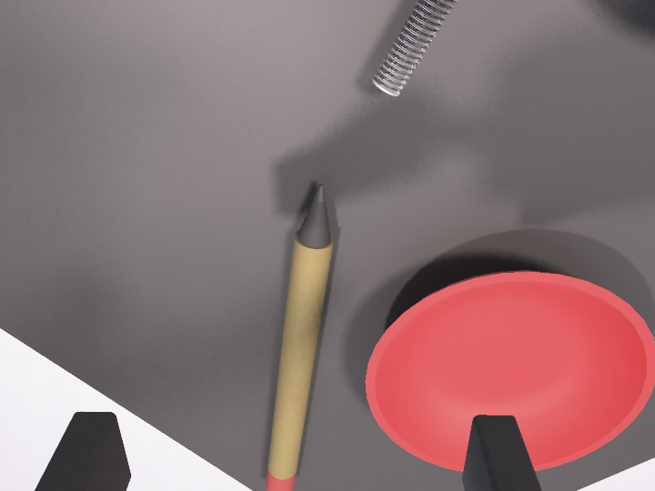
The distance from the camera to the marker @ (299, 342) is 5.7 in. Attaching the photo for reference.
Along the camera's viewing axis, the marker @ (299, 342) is 5.7 in out.
